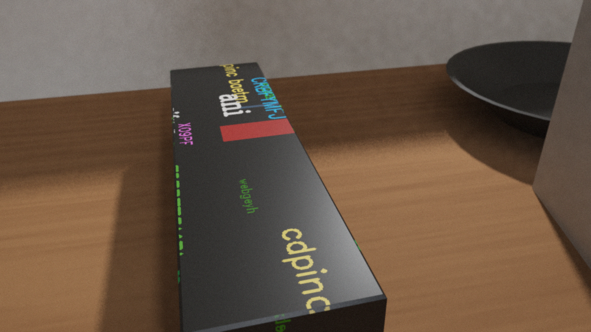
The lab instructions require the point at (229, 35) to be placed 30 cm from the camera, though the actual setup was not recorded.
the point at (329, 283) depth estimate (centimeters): 11
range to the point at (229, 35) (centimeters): 39
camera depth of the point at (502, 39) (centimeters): 44
